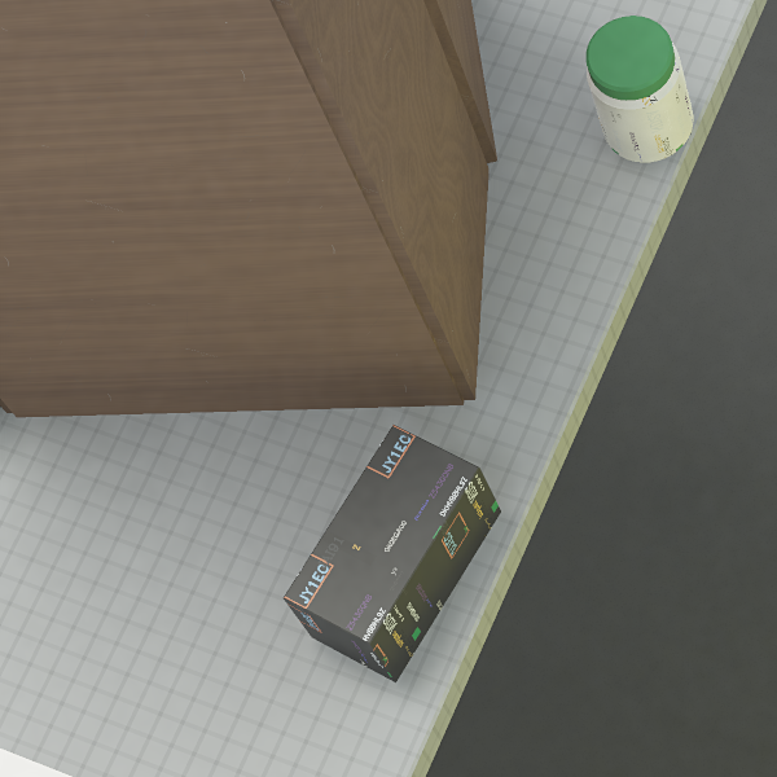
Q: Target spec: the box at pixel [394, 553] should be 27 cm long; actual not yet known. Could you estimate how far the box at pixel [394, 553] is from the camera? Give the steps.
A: Physical span ≈ 13.9 cm
Opposite edges: (334, 648), (453, 455)
Span in pixels = √((453 − 334)² + (648 − 455)²) = 227 px
Focal length ≈ 2830 px
Distance = focal length × physical span ÷ span in pixels = 2830 × 13.9 ÷ 227 = 173.3 cm
